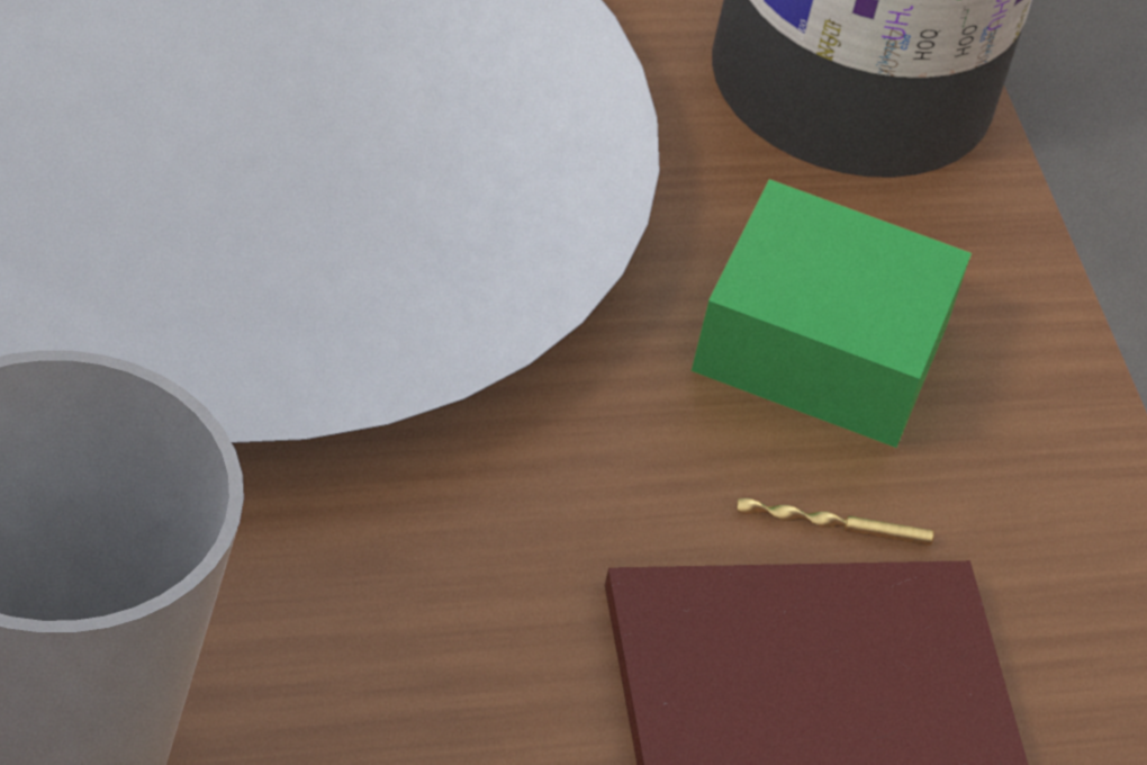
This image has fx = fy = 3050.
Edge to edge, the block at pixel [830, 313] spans 6.1 cm.
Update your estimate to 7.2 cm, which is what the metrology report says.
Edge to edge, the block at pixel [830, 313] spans 7.2 cm.
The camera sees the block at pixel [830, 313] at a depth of 96.7 cm.
